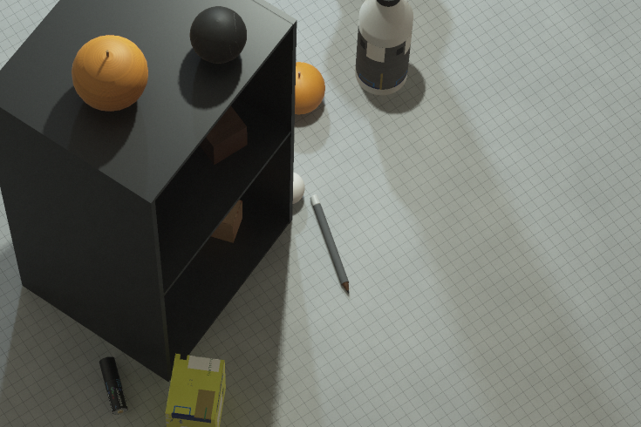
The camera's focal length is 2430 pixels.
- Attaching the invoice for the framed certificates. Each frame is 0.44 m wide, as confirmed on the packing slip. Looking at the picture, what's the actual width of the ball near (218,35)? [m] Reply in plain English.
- It's about 0.05 m across.
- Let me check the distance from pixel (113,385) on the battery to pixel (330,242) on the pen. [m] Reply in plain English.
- Just about 0.31 m.
